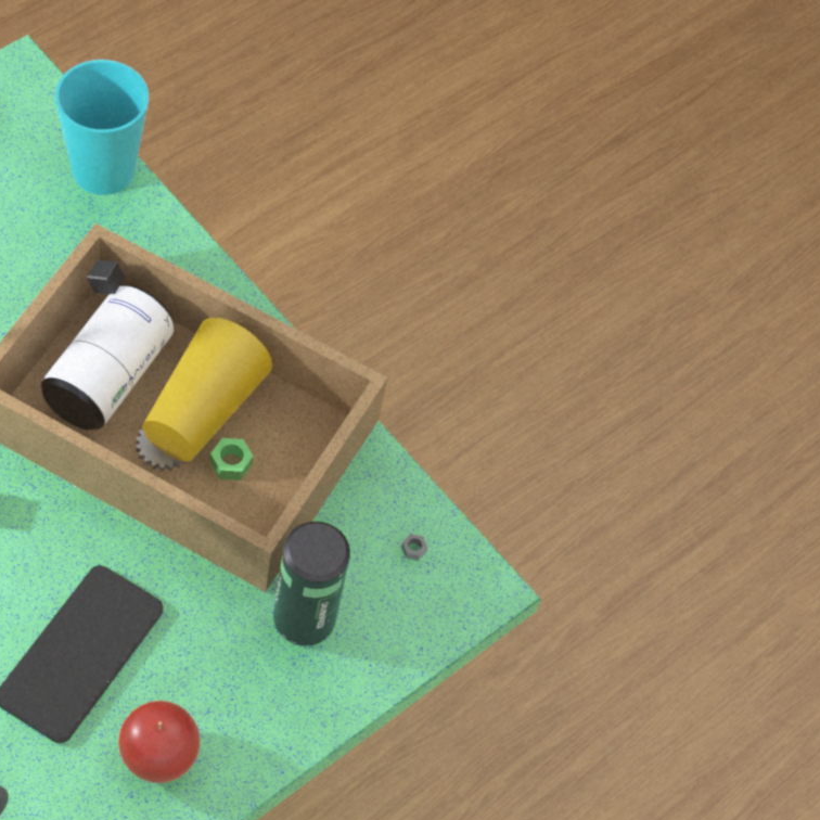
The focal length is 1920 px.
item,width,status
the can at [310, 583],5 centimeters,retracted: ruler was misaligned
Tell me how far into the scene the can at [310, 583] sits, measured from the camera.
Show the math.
Real size ≈ 5.1 cm
Opposite edges: (279, 576), (341, 590)
Size in pixels = √((341 - 279)² + (590 - 576)²) = 64 px
Depth = focal length × real size / size in pixels = 1920 × 5.1 / 64 = 153.0 cm
